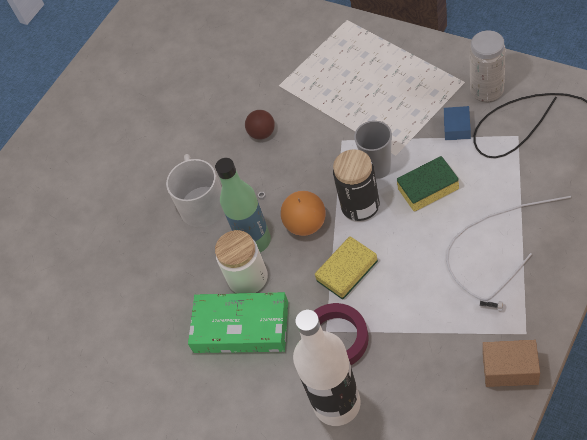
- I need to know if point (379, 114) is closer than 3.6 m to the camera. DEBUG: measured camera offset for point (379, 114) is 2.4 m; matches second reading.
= Yes
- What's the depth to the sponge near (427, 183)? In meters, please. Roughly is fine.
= 2.2
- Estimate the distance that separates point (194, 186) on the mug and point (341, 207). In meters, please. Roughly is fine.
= 0.4
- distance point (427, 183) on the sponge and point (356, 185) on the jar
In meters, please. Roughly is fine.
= 0.2
